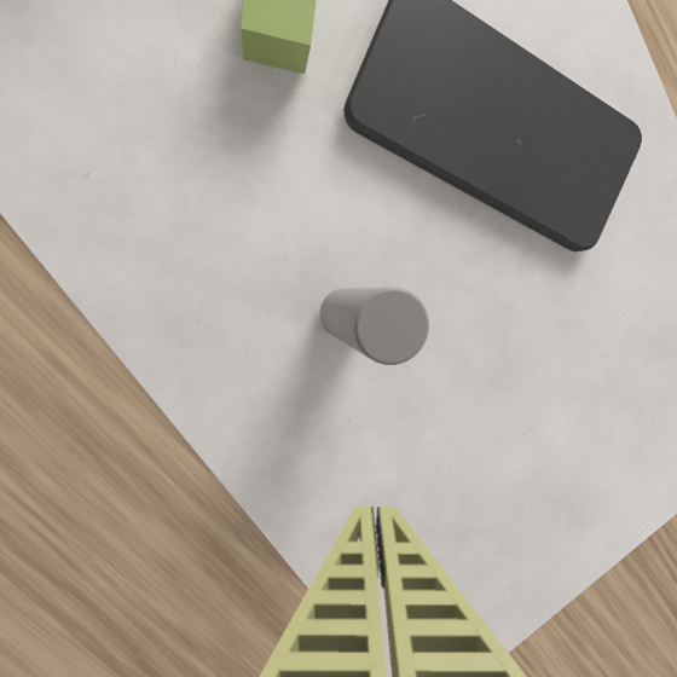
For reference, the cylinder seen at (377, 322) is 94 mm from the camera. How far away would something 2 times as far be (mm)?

188

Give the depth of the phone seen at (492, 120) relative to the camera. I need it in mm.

145

